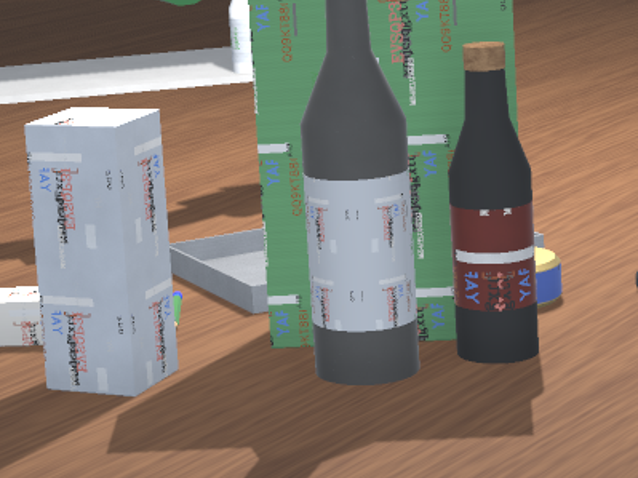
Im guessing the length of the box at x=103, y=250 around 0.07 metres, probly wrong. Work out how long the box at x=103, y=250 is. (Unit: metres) 0.21 metres
